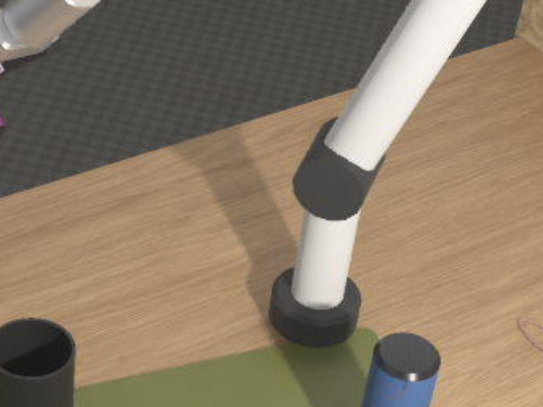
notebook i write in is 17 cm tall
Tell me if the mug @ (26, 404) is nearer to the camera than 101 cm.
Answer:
no
